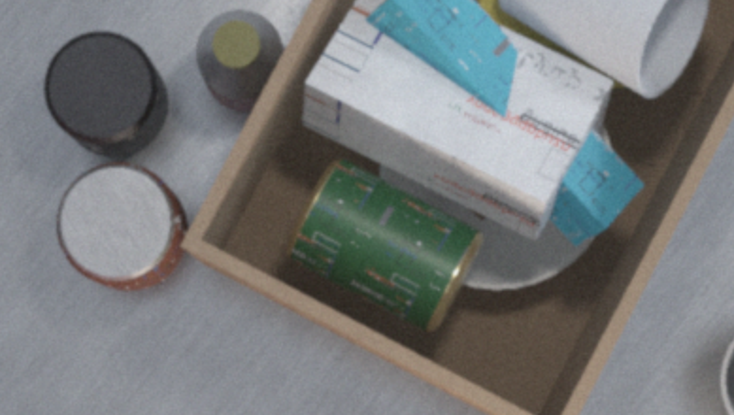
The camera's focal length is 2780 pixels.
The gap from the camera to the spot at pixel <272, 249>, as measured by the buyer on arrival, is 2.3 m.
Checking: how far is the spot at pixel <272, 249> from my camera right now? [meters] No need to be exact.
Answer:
2.3 m
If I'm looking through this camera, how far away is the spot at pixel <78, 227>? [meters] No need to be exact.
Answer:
2.2 m
